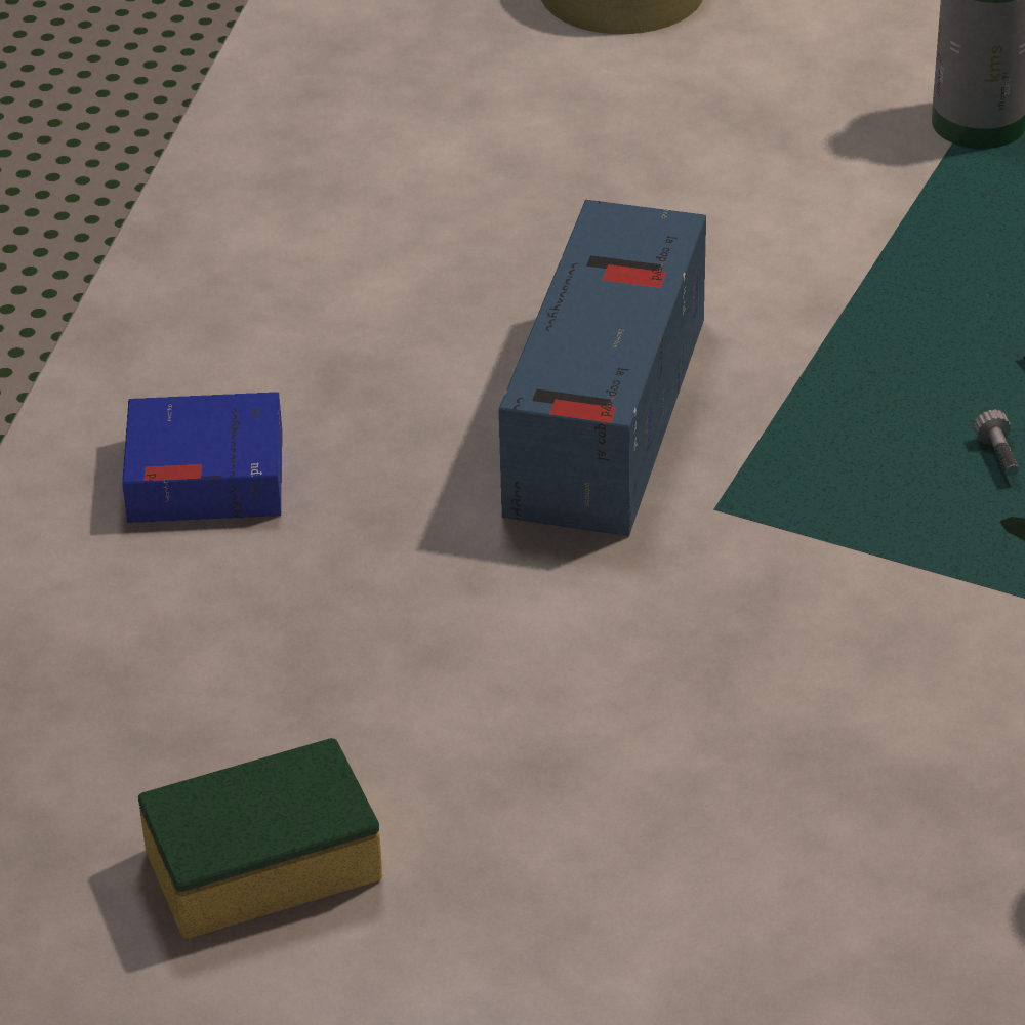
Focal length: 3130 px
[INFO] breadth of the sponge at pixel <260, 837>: 0.07 metres
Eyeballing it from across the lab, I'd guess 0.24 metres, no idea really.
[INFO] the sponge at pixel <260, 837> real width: 0.07 metres
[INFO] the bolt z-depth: 1.72 metres
